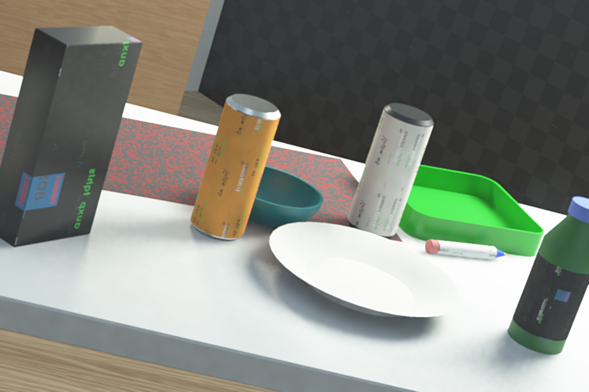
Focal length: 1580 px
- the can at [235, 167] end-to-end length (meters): 0.14
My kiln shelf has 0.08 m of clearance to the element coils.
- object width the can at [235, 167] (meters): 0.05
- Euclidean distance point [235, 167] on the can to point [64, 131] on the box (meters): 0.2
